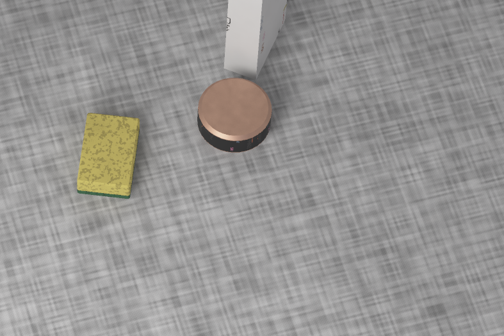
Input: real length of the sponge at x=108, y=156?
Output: about 0.1 m
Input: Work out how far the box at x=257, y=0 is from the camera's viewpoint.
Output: about 3.9 m
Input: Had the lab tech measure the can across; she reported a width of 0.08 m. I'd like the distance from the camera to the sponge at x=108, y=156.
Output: about 3.77 m
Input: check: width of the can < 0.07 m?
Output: no
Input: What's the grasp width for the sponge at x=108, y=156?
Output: about 0.06 m
